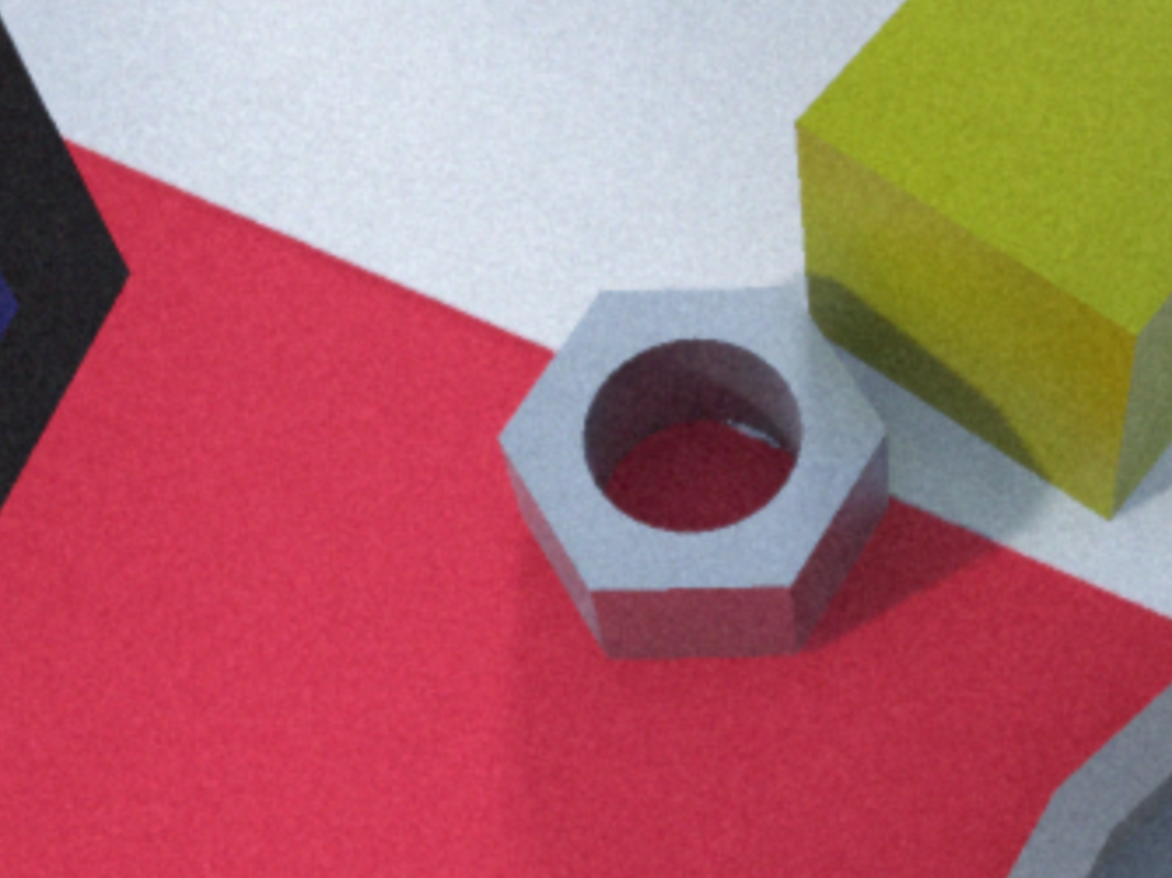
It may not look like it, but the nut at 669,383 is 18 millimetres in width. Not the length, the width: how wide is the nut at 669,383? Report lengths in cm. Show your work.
True size = 1.8 cm (your figure)
No estimate is needed, so the answer is 1.8 cm.
